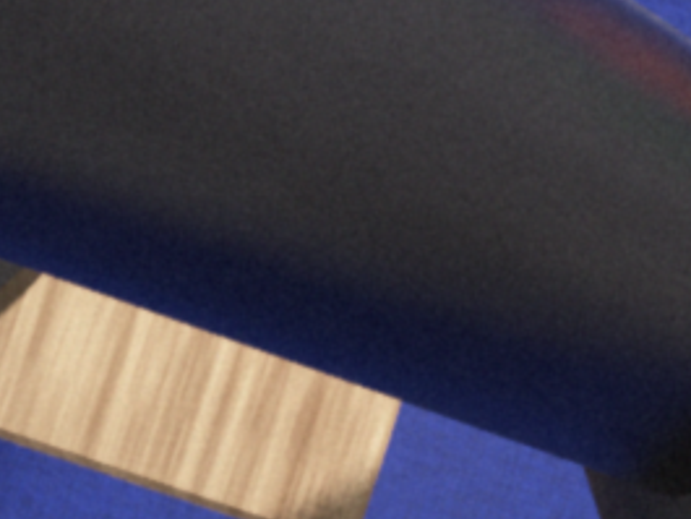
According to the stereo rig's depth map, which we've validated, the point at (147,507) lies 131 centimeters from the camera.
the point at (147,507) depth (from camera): 131 centimeters.
